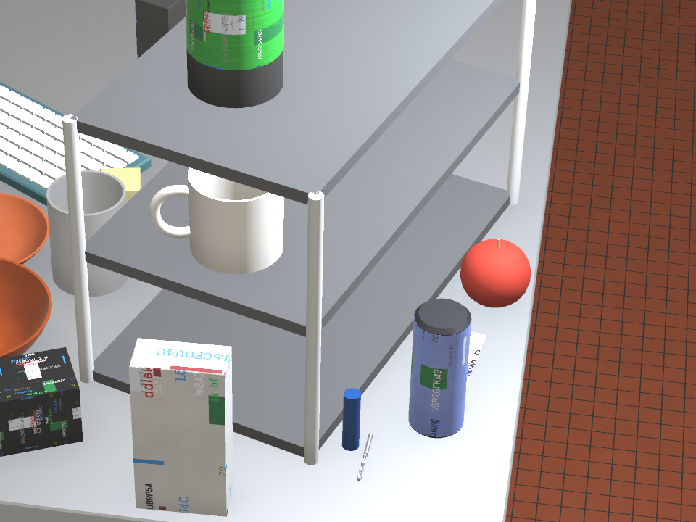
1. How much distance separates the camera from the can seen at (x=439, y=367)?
about 1.93 meters
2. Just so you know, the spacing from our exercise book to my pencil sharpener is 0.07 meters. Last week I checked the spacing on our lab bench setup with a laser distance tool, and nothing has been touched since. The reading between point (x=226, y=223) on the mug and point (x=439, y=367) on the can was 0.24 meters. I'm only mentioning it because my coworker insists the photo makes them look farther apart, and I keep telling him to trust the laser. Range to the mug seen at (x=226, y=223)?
about 1.9 meters
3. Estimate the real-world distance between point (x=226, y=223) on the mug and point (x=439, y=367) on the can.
0.24 meters
